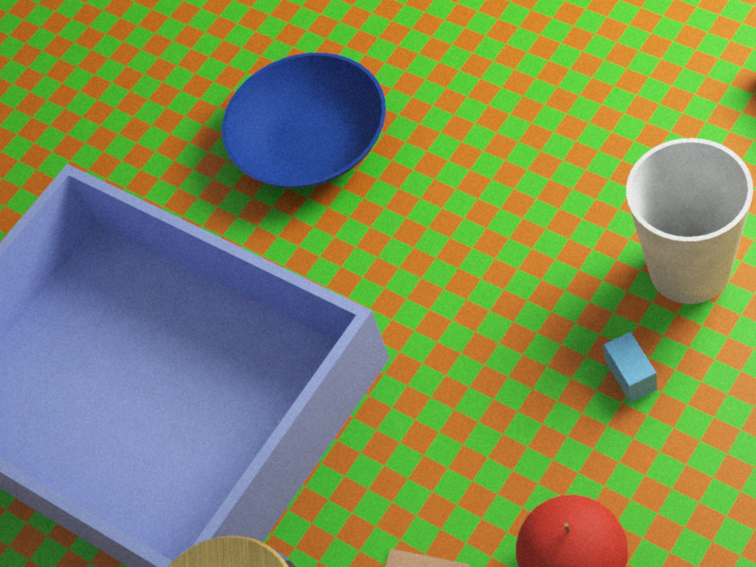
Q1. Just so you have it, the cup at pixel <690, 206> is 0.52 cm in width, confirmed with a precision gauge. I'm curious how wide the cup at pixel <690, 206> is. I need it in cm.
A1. Roughly 7 cm. The 0.52 cm figure must have the wrong number or unit.

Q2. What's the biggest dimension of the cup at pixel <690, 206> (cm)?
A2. I make the cup at pixel <690, 206> about 11 cm.

